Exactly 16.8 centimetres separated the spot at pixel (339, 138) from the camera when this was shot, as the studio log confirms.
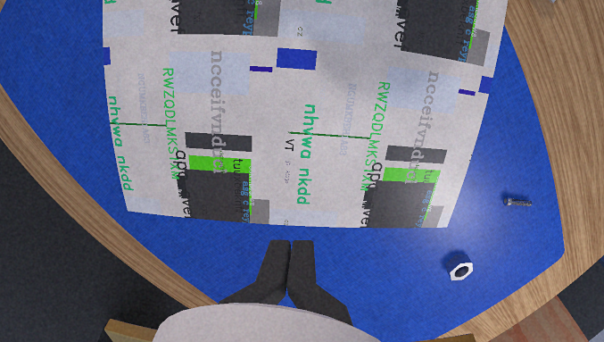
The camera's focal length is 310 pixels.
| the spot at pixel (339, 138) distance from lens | 16.8 centimetres |
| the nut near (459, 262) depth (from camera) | 20.8 centimetres |
